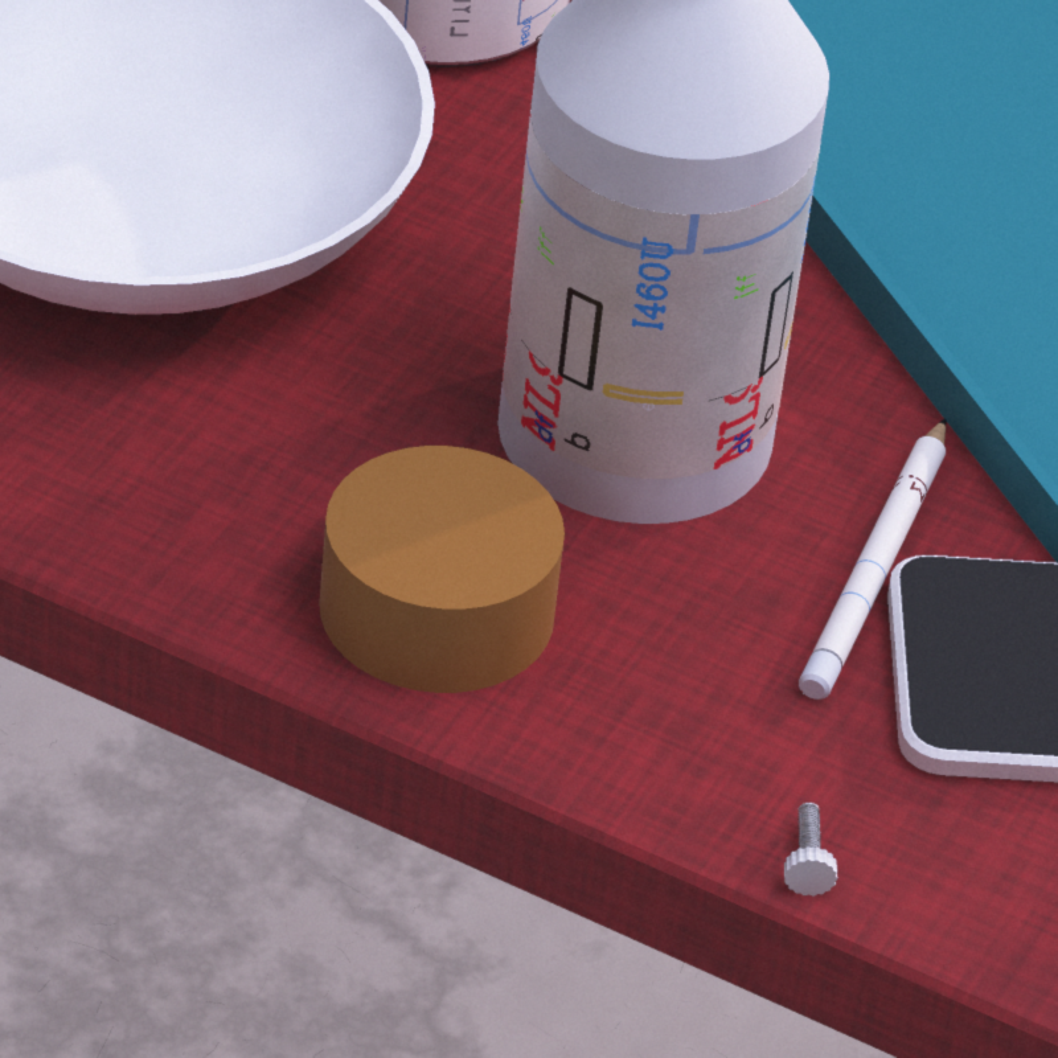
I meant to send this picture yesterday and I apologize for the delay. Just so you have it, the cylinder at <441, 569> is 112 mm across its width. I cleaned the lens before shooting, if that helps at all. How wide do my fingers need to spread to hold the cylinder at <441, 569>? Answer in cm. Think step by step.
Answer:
Actual size ≈ 11.2 cm (your figure)
No estimate is needed, so the answer is 11.2 cm.
